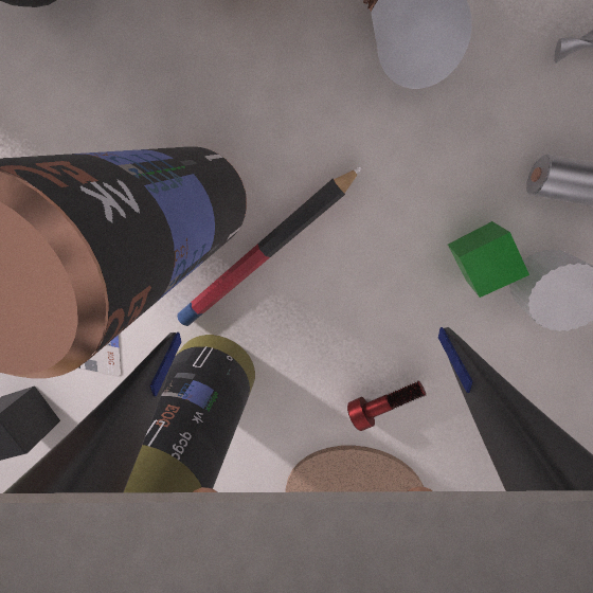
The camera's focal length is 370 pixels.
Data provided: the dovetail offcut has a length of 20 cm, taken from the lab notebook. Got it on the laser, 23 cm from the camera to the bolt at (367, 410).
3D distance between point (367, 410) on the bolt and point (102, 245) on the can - 19 cm
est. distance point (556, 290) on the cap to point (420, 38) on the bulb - 13 cm
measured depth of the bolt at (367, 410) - 23 cm
